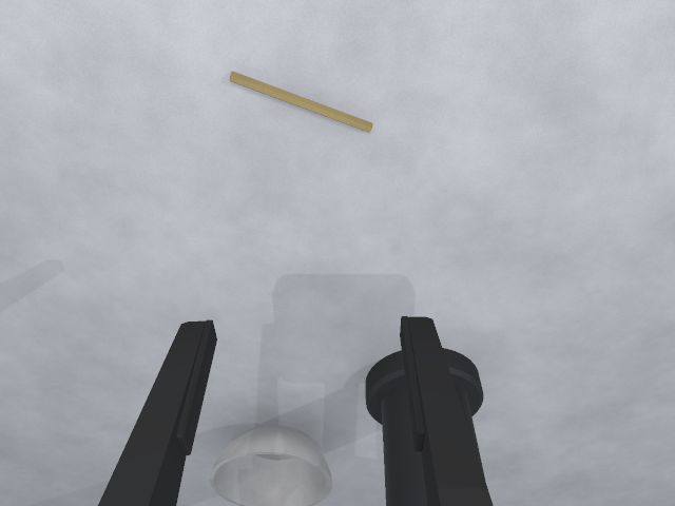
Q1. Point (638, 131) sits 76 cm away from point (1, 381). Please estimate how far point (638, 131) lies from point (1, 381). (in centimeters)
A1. 76 cm

